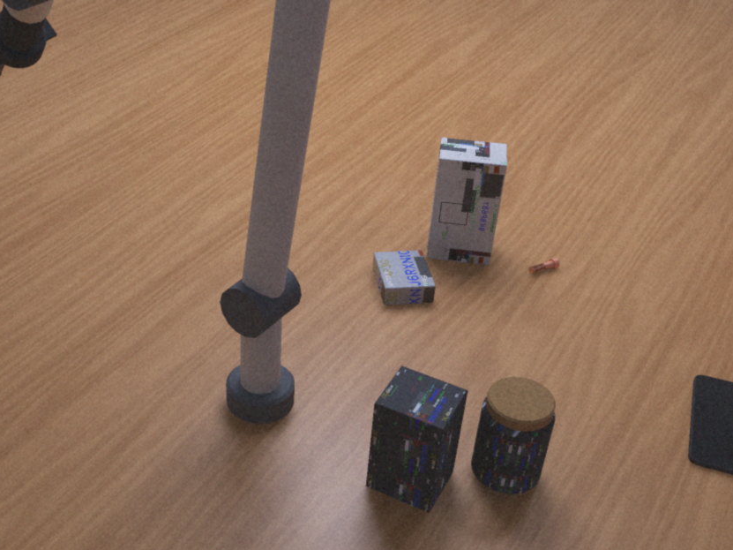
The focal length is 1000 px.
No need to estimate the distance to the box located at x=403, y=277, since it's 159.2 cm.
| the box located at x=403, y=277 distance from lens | 159.2 cm |
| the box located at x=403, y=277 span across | 8.9 cm |
